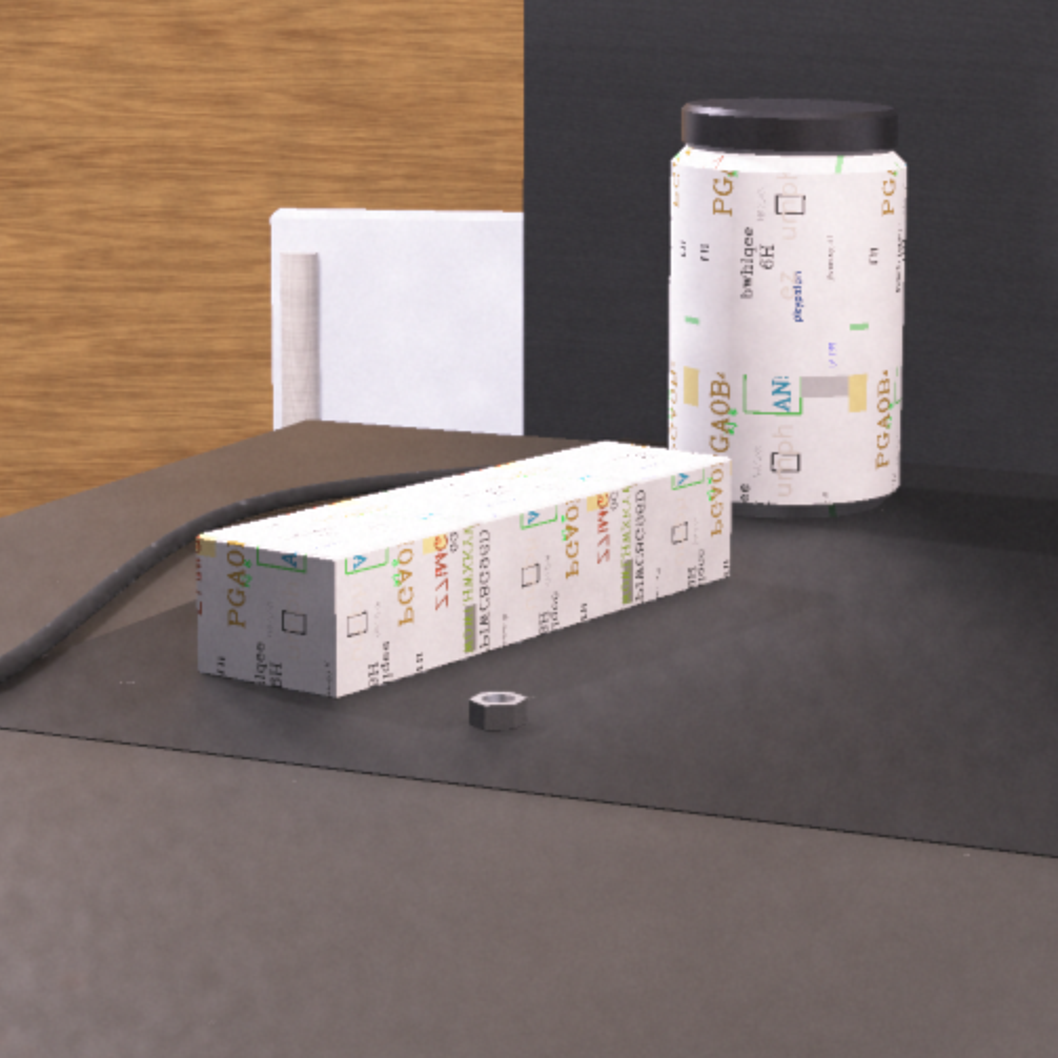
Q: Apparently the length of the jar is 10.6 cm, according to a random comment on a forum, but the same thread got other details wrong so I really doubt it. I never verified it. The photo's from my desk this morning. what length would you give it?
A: Around 14.2 cm, longest side.
